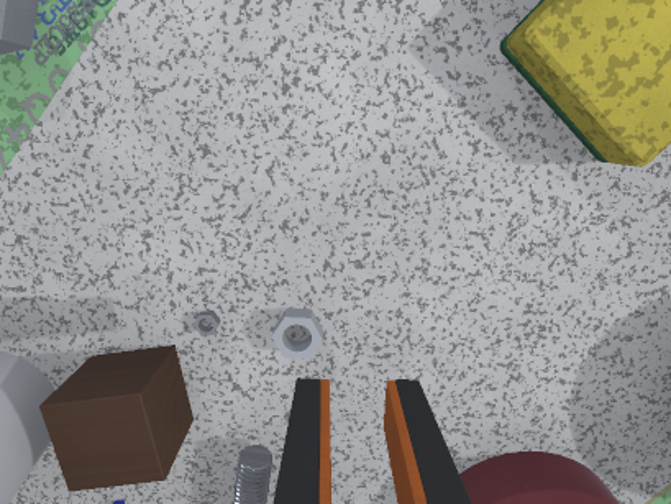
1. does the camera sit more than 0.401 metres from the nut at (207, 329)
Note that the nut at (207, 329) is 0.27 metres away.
No.
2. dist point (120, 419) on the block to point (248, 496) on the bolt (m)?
Straight line: 0.098 metres.
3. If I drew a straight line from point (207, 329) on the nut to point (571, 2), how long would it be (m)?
0.252 metres
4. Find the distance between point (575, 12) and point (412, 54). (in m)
Straight line: 0.075 metres.
